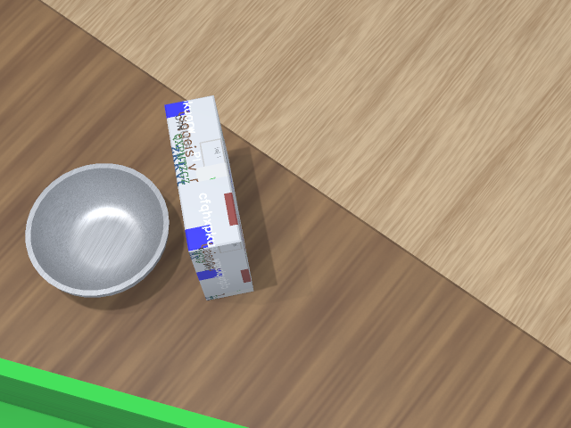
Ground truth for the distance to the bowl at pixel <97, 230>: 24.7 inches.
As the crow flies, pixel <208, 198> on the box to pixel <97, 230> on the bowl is 4 inches.
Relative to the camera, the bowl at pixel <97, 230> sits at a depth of 24.7 inches.
